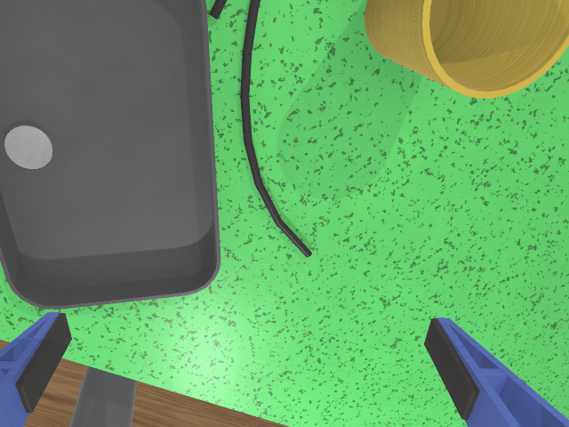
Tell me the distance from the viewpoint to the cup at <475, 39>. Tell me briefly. Roughly 221mm.
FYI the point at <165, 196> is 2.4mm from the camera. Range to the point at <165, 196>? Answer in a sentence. Roughly 244mm. The 2.4mm figure must have the wrong number or unit.
